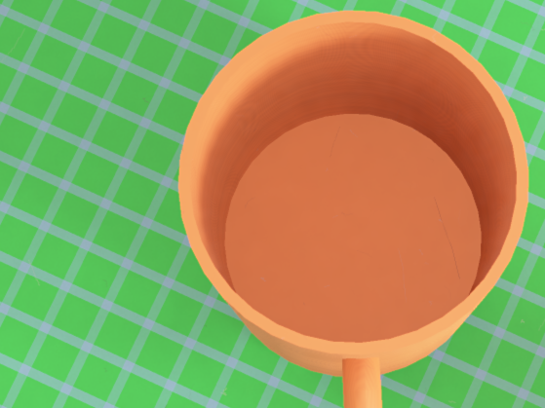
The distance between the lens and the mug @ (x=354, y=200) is 474 millimetres.
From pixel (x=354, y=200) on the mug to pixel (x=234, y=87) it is 98 millimetres.
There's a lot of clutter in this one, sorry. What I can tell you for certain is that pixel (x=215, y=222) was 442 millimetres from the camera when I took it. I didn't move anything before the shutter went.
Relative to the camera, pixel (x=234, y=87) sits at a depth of 388 millimetres.
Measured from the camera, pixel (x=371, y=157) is 476 millimetres away.
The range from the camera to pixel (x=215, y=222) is 442 millimetres.
